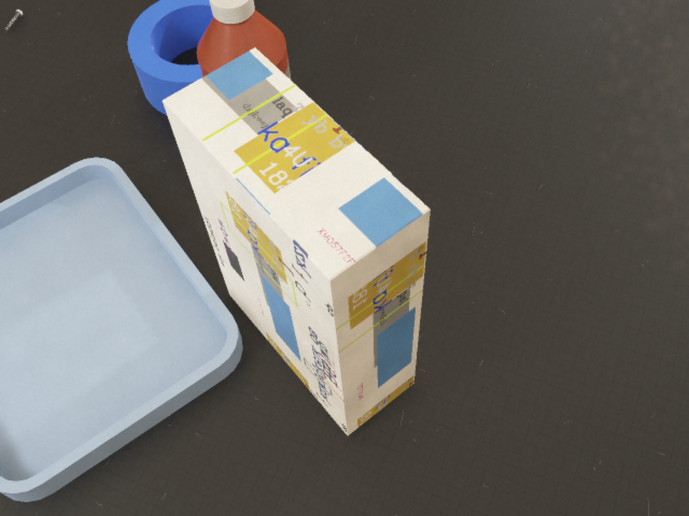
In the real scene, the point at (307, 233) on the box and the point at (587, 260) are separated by 12.3 inches, point to point.
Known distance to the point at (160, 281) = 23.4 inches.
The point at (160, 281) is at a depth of 23.4 inches.
